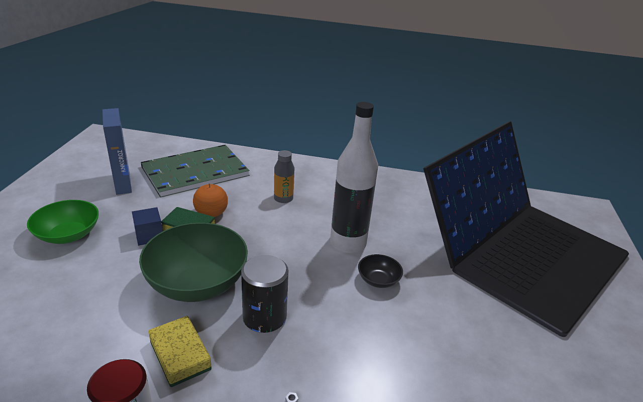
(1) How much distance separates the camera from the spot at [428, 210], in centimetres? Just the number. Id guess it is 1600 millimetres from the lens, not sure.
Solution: 114.5
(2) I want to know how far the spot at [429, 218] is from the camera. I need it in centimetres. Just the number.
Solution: 112
